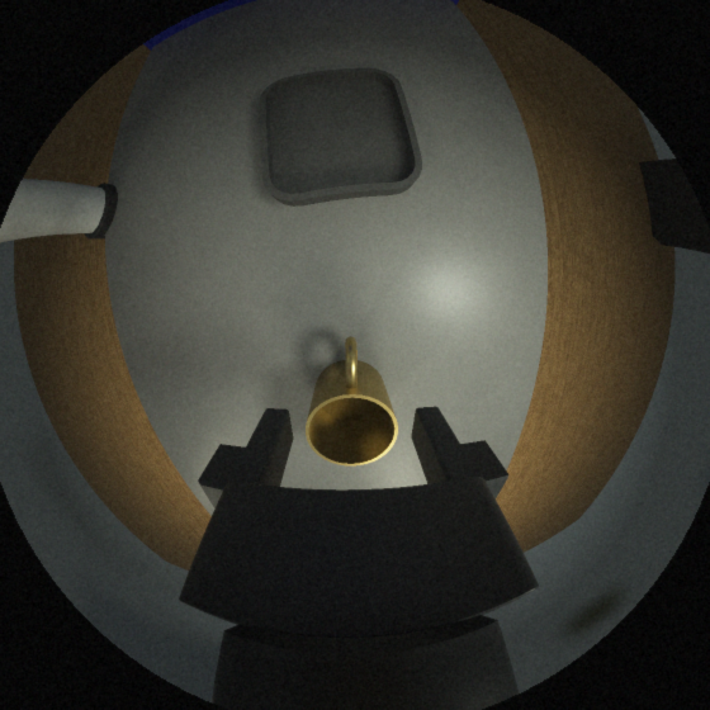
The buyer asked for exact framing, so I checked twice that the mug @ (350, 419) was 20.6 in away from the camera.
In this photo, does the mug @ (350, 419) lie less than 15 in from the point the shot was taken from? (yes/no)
no
